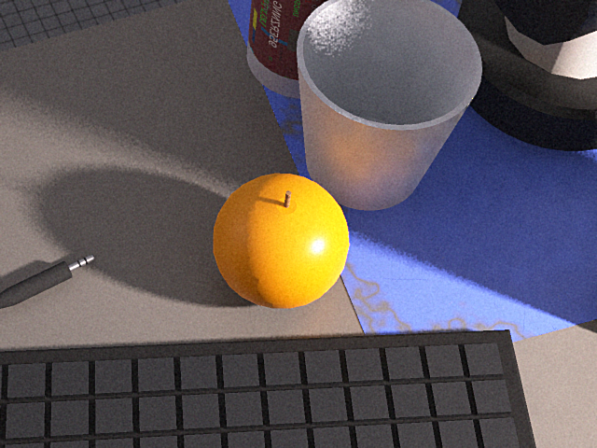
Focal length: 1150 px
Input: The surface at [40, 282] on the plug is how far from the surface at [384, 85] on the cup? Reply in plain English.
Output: Straight-line distance, the surface at [384, 85] on the cup to the surface at [40, 282] on the plug: 20.7 centimetres.
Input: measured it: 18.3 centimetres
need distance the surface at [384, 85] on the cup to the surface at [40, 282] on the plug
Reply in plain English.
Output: The Euclidean distance from the surface at [384, 85] on the cup to the surface at [40, 282] on the plug measures 18.3 centimetres.
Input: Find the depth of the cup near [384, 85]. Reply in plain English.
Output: Measured from the camera, the cup near [384, 85] is 54 centimetres away.
